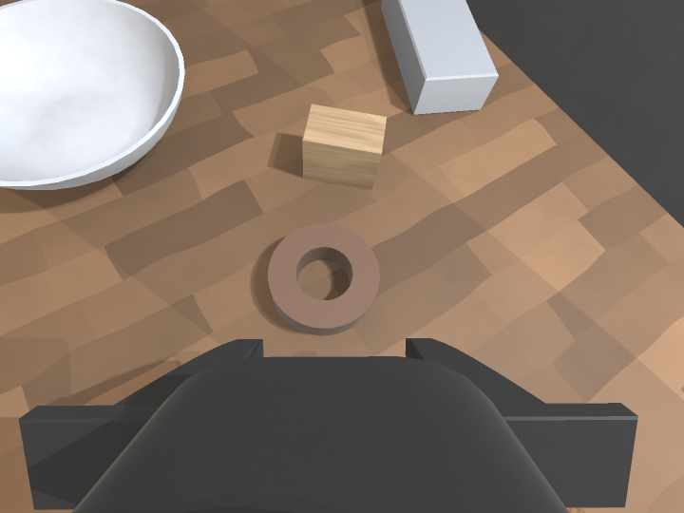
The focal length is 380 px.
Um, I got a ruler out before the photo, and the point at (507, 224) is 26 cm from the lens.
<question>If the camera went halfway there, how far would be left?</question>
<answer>13 cm</answer>
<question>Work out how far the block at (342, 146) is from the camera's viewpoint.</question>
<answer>22.7 cm</answer>
